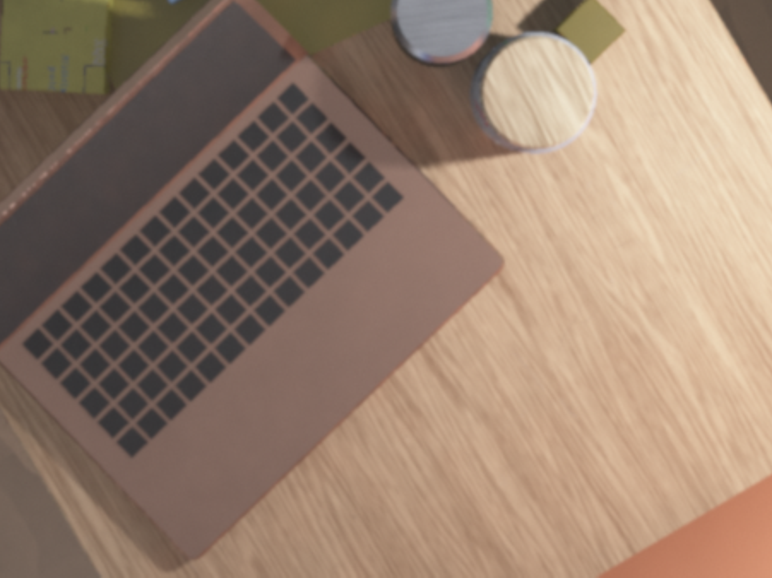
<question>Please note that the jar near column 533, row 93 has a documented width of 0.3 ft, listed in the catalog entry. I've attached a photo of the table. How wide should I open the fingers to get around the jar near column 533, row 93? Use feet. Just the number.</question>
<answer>0.3</answer>
